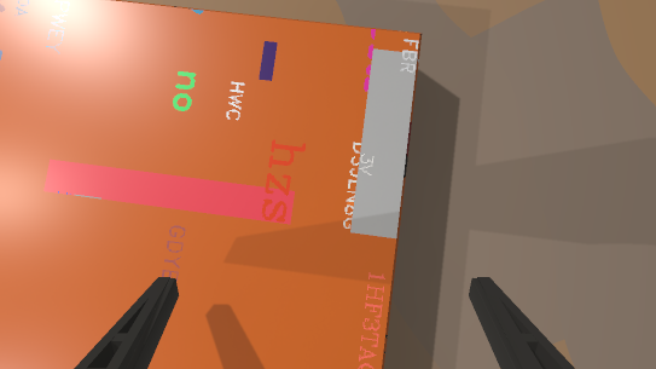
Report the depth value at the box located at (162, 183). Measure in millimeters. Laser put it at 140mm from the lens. The camera is 140mm from the box located at (162, 183).
